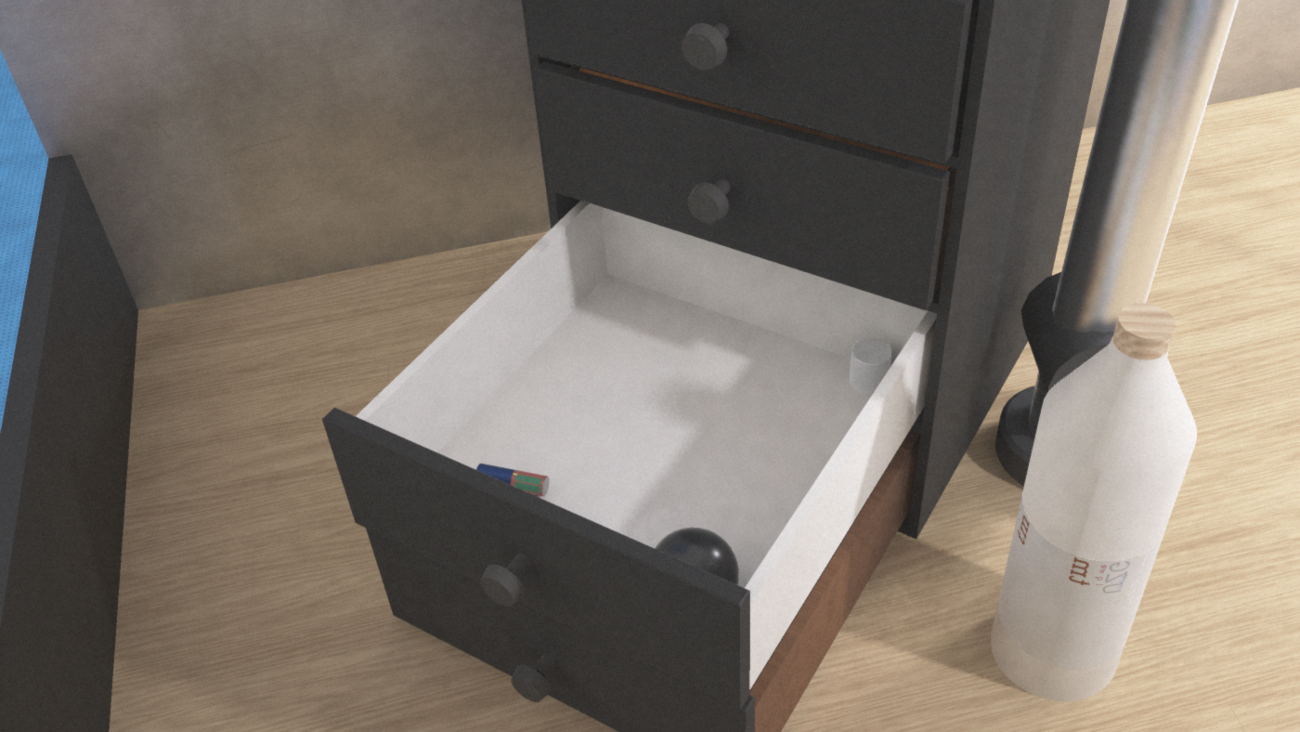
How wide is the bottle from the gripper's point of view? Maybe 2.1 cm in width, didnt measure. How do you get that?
Distance: about 77.3 cm
Opposite edges: (1026, 476), (1167, 525)
Size in the image = sqrt((1167 - 1026)^2 + (525 - 476)^2) = 149 px
Focal length: about 1270 px
True size = distance * size in the image / focal length = 77.3 * 149 / 1270 = 9.1 cm
